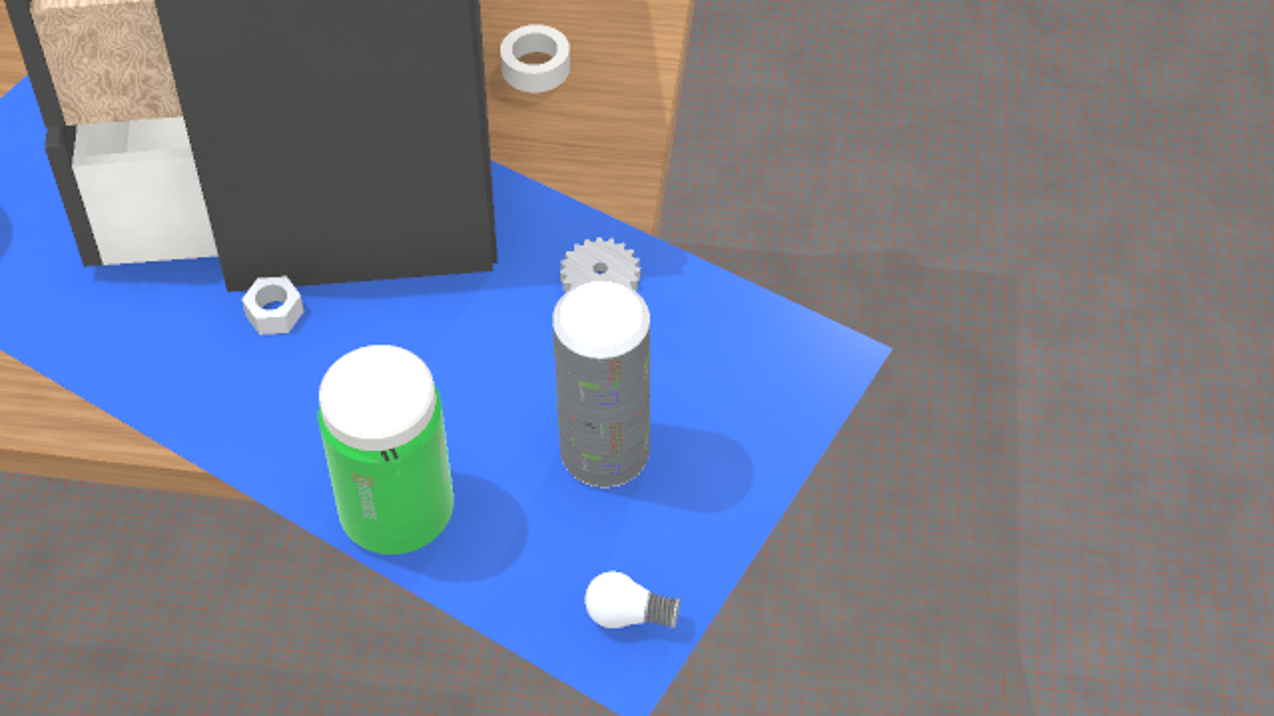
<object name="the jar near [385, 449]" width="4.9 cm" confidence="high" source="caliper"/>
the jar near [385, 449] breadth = 4.9 cm
